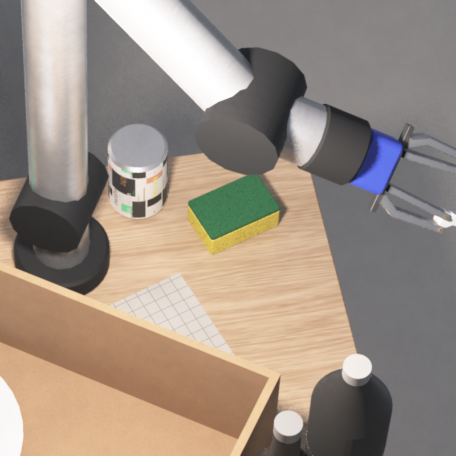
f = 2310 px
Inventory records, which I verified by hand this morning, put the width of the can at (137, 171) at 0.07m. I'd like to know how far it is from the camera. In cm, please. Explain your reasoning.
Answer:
Actual size = 7.0 cm (given)
Opposite edges: (108, 171), (167, 171)
Size in pixels = 167 - 108 = 59 px
Depth = focal length × actual size / size in pixels = 2310 × 7.0 / 59 = 274.1 cm
